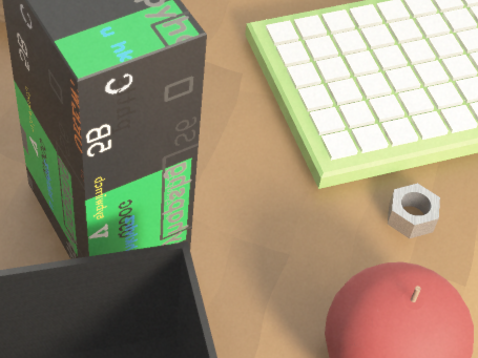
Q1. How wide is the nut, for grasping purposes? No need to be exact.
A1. about 3 centimetres

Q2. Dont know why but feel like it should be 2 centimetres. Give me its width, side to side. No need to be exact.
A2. about 3 centimetres

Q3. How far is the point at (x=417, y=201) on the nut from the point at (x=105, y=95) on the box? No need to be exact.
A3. about 23 centimetres

